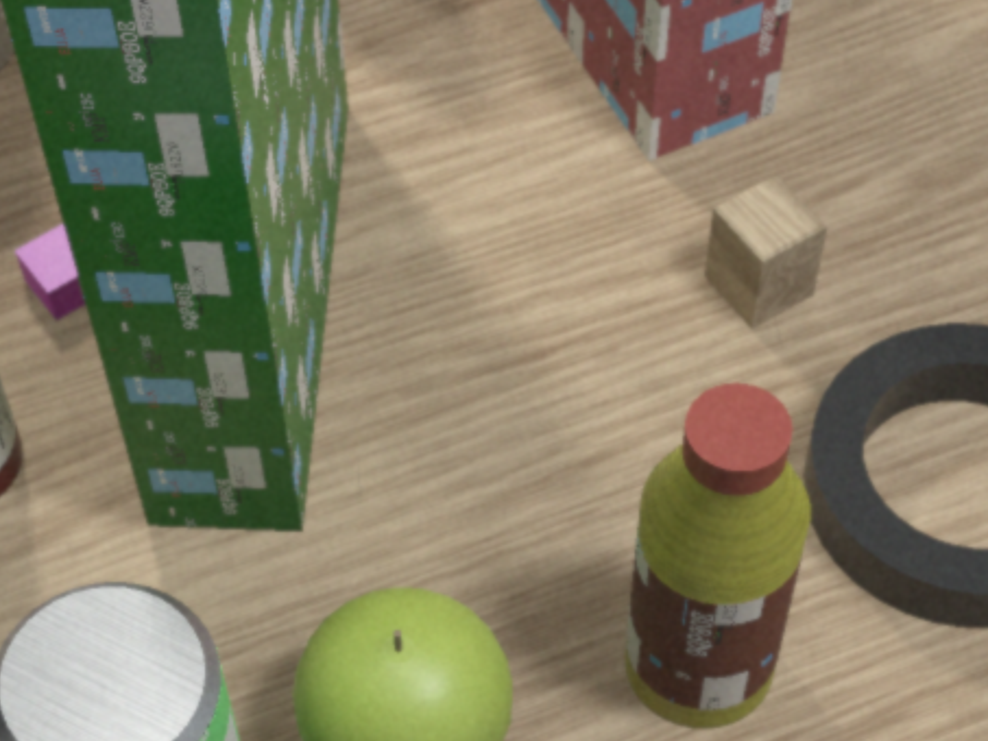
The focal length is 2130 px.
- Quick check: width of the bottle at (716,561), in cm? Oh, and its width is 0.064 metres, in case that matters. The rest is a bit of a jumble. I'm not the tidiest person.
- 6.4 centimeters
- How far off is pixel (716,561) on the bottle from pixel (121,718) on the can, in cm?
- approximately 24.1 centimeters
